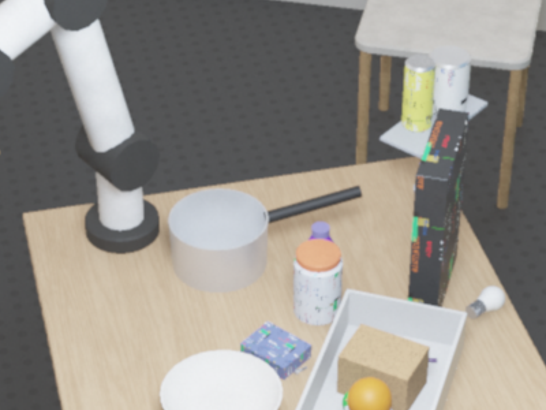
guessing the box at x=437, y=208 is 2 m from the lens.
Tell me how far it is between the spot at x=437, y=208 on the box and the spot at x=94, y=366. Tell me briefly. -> Close to 0.61 m.
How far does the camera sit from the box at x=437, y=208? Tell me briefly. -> I'd say 2.65 m.
